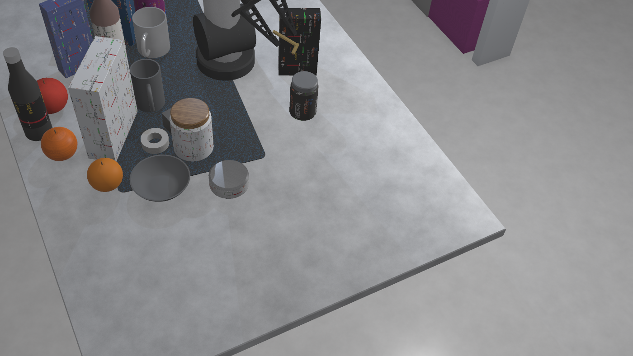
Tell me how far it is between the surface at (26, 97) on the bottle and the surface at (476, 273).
163 centimeters
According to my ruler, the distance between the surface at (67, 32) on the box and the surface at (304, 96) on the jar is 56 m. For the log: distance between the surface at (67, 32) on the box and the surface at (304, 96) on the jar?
I think there's been a mix-up: it looks like 56 centimeters, not 56 m.
